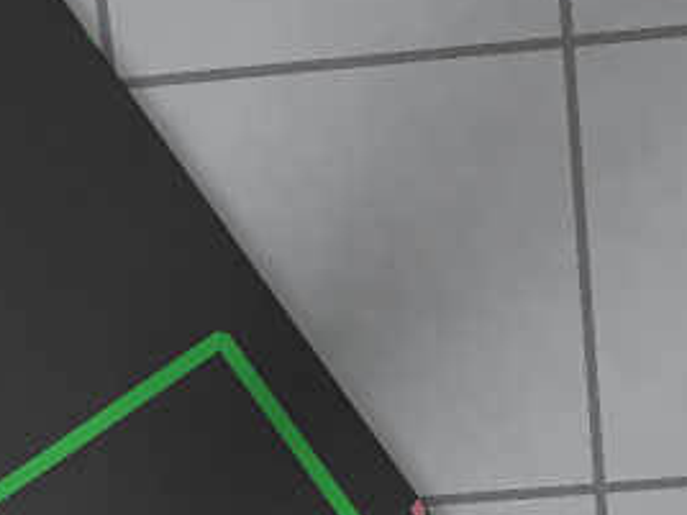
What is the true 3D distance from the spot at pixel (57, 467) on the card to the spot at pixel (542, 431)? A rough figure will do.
2in
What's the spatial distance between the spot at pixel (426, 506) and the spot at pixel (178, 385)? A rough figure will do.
1in
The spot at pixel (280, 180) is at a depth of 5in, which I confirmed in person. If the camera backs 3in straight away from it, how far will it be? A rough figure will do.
8in
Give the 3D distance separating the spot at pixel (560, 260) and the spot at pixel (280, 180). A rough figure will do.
1in
